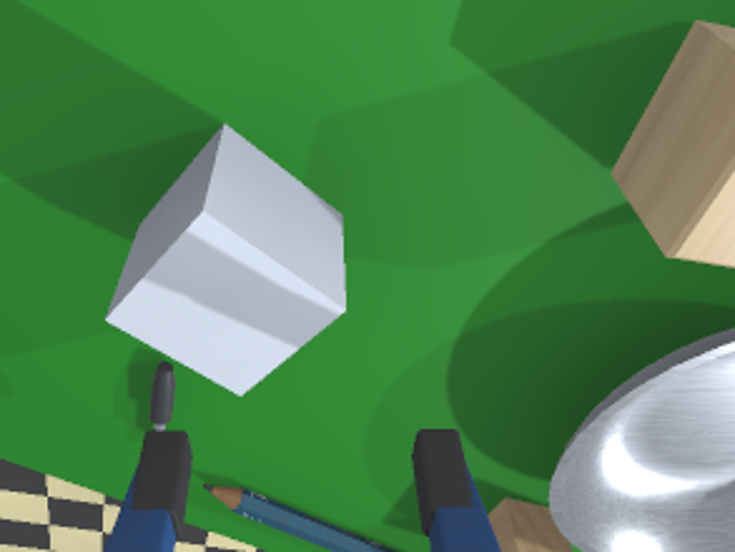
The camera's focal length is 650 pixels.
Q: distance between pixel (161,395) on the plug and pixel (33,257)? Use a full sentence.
From pixel (161,395) on the plug to pixel (33,257) it is 5.1 cm.
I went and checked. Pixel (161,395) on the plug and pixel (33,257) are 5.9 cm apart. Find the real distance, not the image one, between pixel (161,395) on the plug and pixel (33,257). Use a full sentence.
Between pixel (161,395) on the plug and pixel (33,257), the distance is 5.9 cm.
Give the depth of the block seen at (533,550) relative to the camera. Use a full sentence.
The range from the camera to the block seen at (533,550) is 24.9 cm.
